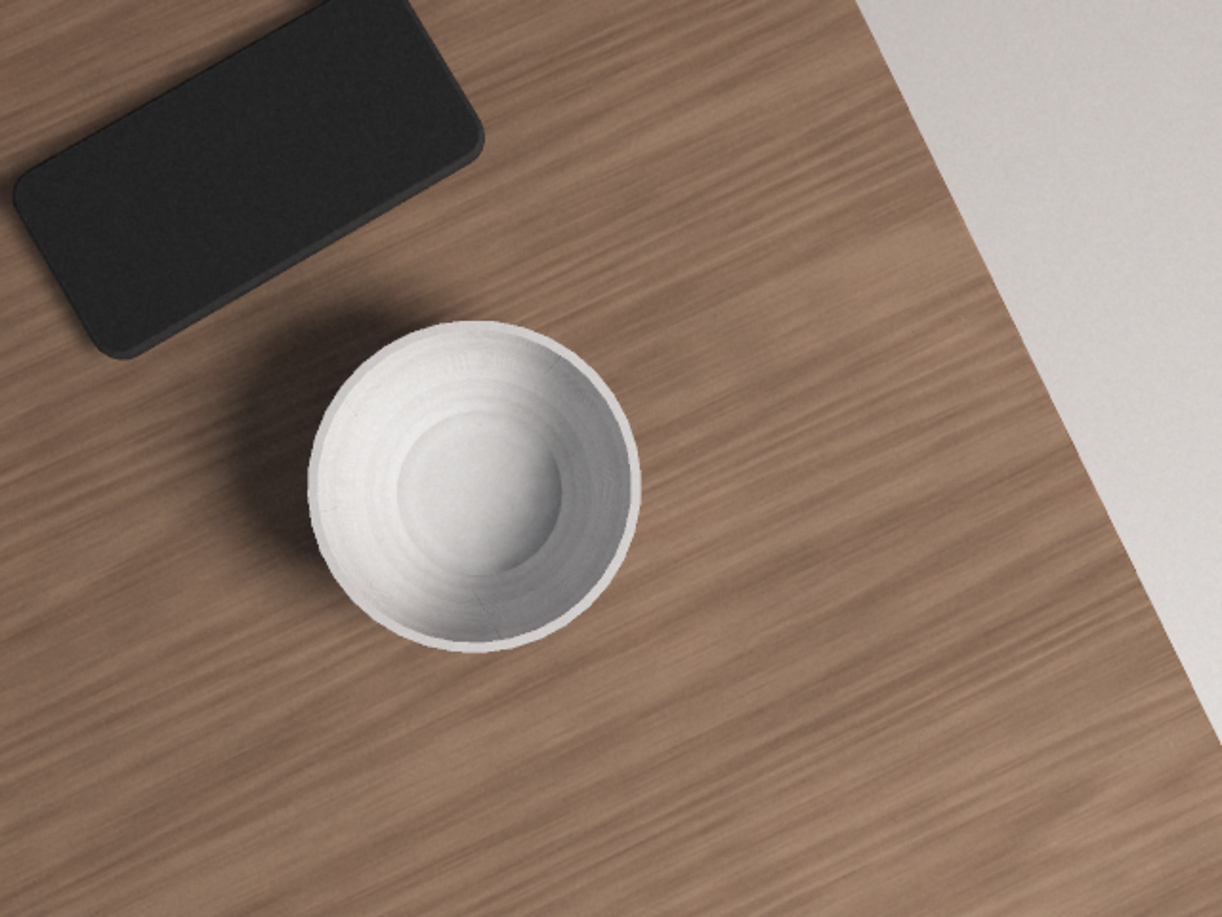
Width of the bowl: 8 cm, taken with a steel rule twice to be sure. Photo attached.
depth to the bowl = 47 cm
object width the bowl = 8 cm
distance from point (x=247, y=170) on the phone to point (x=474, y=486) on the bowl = 10 cm
